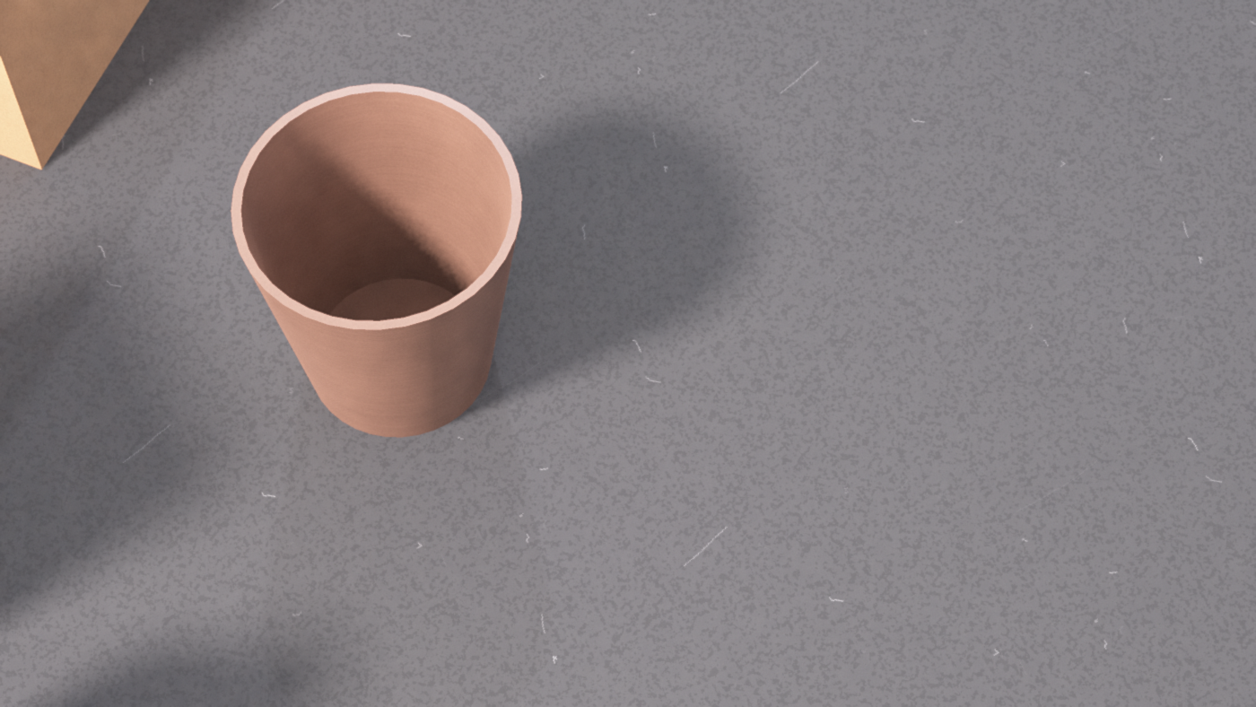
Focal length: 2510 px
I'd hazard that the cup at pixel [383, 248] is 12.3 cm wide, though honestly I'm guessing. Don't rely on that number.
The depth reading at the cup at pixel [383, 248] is 85.6 cm.
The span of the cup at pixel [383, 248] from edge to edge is 8.5 cm.
